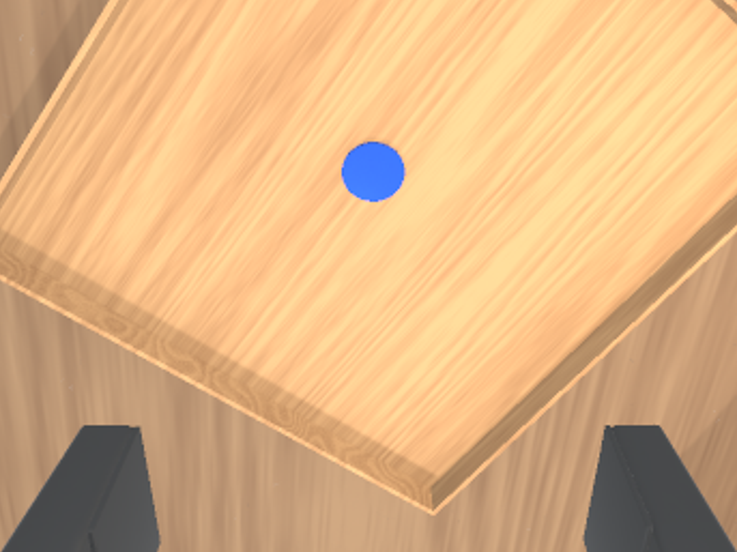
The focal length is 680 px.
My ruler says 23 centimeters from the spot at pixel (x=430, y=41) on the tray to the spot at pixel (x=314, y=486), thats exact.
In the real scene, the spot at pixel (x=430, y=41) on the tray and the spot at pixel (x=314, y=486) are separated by 23 centimeters, point to point.
